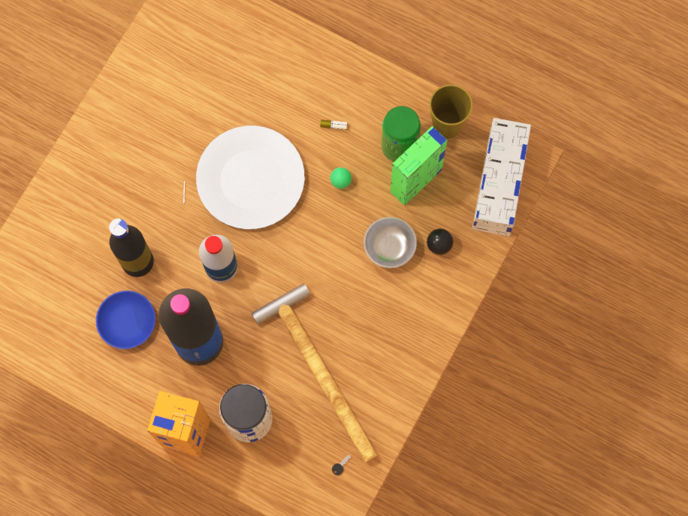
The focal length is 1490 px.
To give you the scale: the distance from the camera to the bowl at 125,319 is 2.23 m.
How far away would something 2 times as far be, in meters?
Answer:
That comes to 4.46 m.
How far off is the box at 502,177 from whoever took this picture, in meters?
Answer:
It's 2.22 m away.
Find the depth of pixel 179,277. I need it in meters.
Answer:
It's 2.25 m away.
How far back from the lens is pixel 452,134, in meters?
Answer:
That's 2.28 m.
